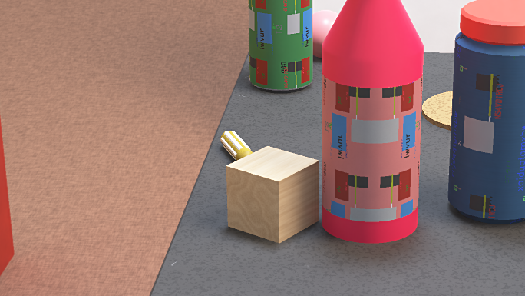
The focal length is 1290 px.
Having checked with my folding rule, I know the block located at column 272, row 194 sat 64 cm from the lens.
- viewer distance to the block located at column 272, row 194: 64 cm.
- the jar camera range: 63.8 cm.
